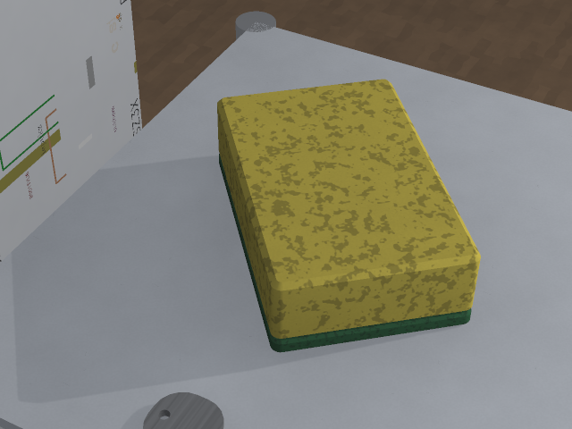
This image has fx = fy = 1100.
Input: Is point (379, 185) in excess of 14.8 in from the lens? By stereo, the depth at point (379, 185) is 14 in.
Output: nope
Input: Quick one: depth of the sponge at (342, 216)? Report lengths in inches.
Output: 13.5
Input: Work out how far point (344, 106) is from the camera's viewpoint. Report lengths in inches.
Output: 15.3
